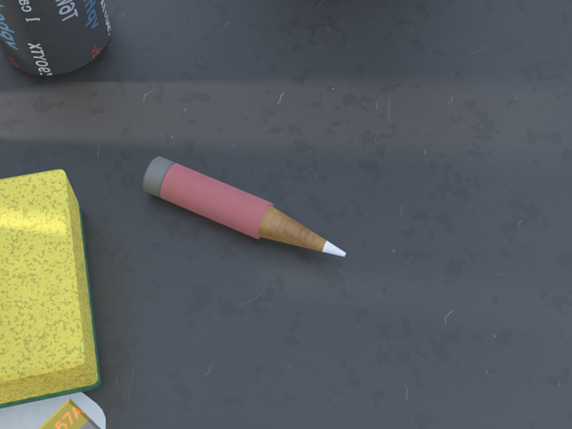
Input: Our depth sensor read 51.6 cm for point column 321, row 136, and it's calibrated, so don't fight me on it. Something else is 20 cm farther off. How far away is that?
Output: 71.6 cm
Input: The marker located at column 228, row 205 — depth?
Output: 46.5 cm
